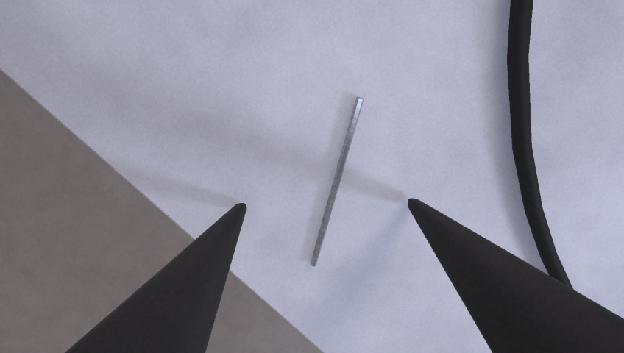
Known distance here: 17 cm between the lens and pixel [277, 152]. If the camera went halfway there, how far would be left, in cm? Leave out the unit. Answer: 8.5
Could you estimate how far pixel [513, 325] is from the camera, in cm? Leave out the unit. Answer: 9.1
